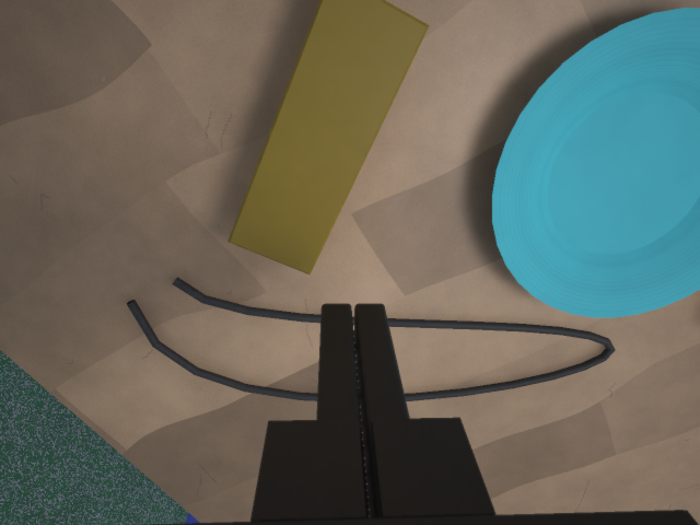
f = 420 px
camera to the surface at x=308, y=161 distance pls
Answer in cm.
17.9
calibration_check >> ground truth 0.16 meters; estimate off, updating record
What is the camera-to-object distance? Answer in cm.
16
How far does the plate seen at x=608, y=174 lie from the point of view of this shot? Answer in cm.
18.2
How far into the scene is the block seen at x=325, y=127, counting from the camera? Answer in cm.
15.5
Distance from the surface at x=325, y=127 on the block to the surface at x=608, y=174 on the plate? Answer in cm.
12.4
